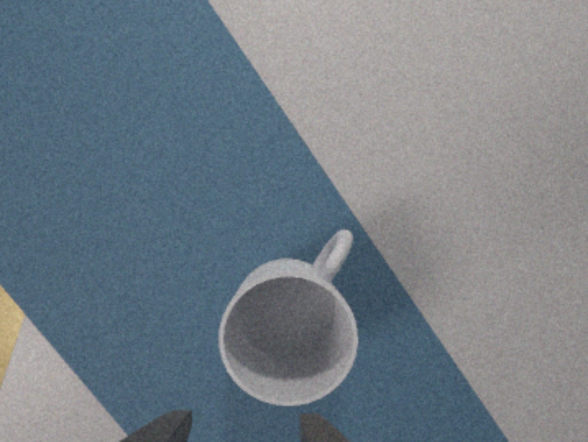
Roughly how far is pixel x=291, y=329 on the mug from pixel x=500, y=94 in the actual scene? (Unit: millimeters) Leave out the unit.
246
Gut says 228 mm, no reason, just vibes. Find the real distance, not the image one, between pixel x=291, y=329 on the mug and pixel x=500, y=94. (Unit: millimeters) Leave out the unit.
246
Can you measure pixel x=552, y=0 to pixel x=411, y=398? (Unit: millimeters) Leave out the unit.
325
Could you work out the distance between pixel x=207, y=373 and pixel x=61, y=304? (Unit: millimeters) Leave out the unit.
145
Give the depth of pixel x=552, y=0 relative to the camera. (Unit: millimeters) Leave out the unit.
370
